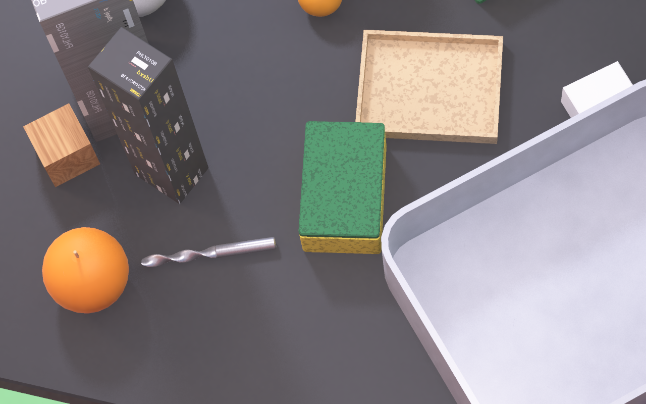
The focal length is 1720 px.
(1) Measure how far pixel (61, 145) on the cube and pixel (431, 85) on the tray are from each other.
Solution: 0.3 m
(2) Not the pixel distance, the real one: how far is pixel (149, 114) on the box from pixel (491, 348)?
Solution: 0.32 m
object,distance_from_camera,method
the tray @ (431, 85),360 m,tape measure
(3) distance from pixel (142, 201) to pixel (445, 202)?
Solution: 0.25 m
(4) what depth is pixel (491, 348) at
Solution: 1.32 m
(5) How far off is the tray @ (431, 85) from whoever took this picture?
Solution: Roughly 1.41 m. The 360 m figure must have the wrong number or unit.
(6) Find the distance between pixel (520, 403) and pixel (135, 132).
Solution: 0.35 m
